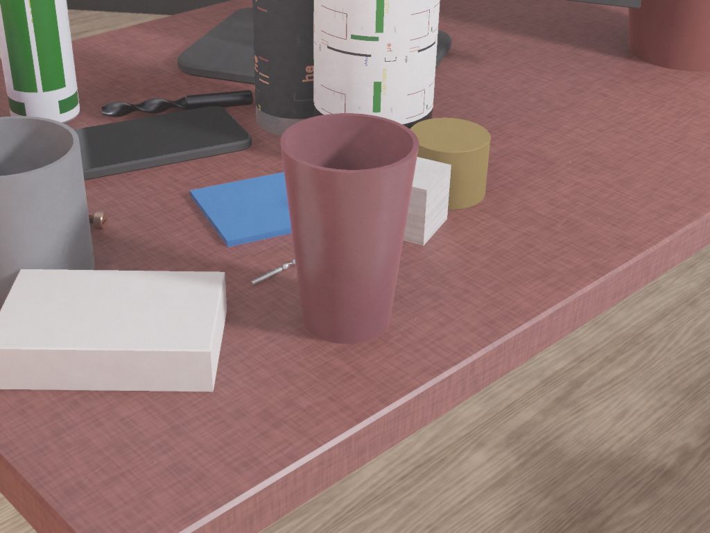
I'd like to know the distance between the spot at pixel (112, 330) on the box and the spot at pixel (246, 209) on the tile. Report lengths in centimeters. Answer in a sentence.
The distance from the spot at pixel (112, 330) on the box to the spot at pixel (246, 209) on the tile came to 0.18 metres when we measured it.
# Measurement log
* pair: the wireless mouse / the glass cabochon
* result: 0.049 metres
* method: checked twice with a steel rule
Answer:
Measured point to point, the spot at pixel (112, 330) on the box and the spot at pixel (246, 209) on the tile are 18 cm apart.
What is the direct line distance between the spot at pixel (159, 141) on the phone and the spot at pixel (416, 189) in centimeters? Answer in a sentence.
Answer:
The direct distance between the spot at pixel (159, 141) on the phone and the spot at pixel (416, 189) works out to 22.1 cm.
